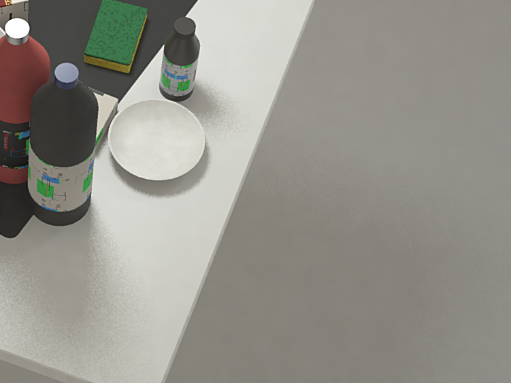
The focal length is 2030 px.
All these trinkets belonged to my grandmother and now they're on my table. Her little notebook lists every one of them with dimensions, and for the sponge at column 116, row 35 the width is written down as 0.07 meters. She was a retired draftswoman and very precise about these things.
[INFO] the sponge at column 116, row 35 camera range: 2.96 meters.
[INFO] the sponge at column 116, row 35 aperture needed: 0.07 meters.
